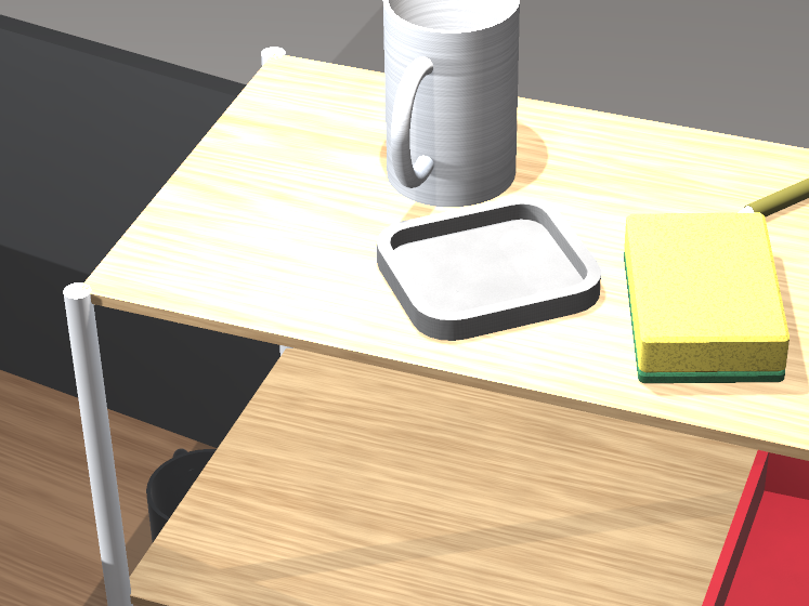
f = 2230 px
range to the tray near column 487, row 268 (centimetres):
116.2
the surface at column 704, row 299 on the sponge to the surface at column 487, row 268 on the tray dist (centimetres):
12.4
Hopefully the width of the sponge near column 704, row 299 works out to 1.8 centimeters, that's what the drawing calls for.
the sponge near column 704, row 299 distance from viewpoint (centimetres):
109.6
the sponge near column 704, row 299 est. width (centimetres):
7.5
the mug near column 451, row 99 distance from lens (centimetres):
116.6
